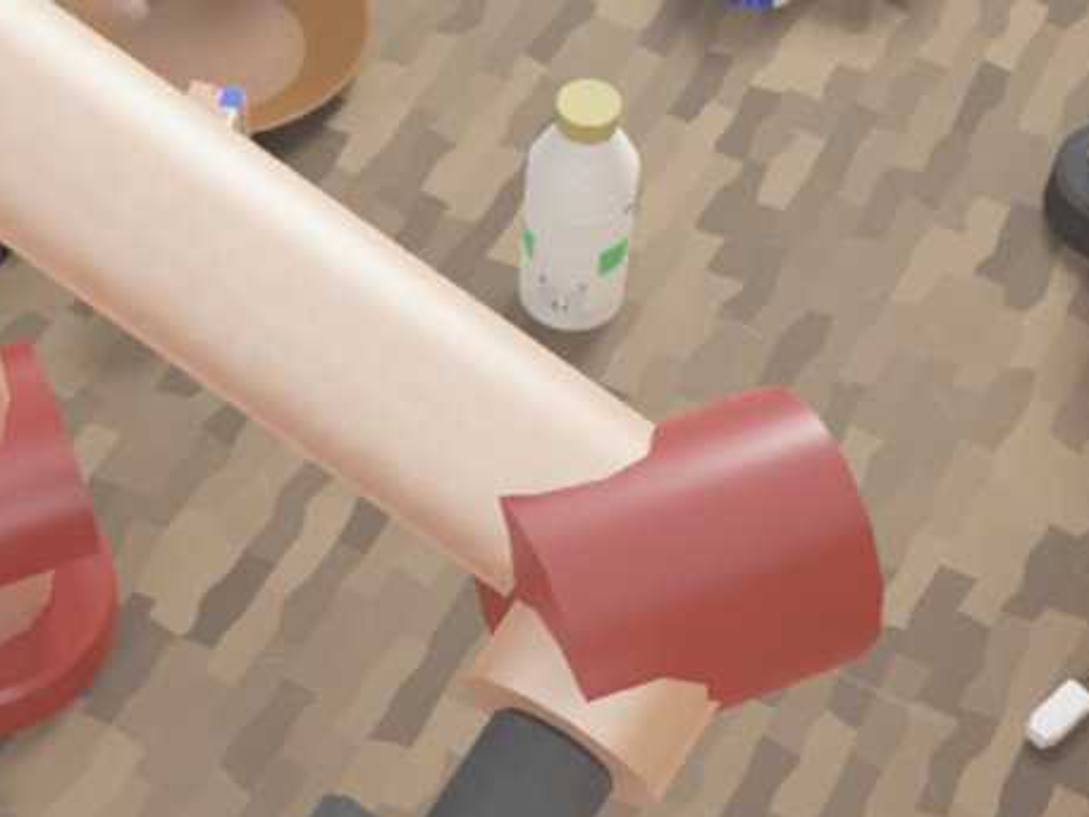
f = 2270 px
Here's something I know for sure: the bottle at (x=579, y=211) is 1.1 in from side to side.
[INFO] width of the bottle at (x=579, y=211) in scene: 1.1 in
